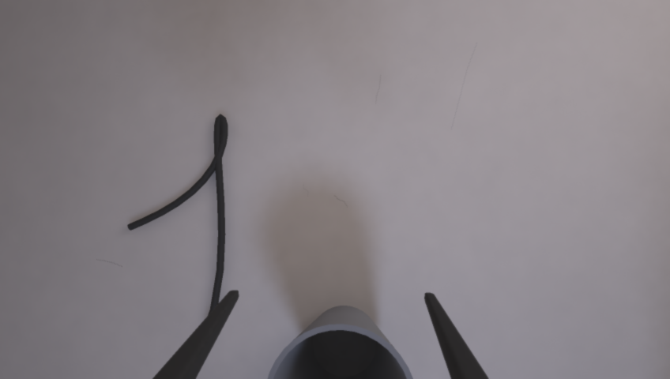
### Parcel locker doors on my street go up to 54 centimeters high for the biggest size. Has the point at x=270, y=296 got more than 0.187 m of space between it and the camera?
Yes

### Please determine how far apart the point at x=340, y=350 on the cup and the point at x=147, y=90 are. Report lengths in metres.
~0.274 m

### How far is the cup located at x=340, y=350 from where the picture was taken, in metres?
~0.264 m

